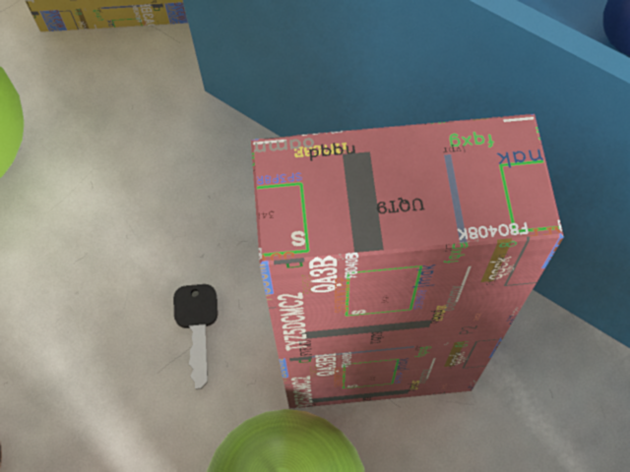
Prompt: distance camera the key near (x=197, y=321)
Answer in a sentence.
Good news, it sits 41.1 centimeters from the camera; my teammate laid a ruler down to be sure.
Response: It's 41.1 centimeters away.

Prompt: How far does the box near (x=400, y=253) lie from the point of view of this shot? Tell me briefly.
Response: Depth: 23.8 centimeters.

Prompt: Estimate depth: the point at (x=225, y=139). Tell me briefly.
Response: Depth: 45.7 centimeters.

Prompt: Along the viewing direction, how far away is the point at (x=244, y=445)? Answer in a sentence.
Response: The depth is 33.3 centimeters.

